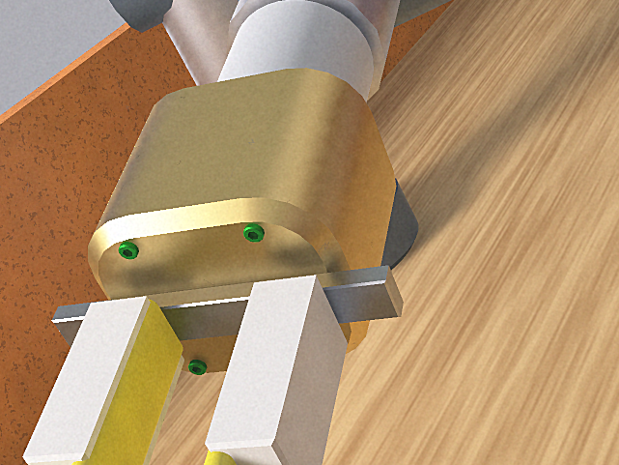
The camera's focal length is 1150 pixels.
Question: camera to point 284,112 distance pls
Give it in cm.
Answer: 29.6

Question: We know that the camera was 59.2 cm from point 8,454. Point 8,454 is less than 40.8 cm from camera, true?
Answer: no

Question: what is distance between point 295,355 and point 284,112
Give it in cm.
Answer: 7.2

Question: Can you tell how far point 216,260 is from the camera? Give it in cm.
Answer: 28.3

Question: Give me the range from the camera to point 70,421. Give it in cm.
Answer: 26.1

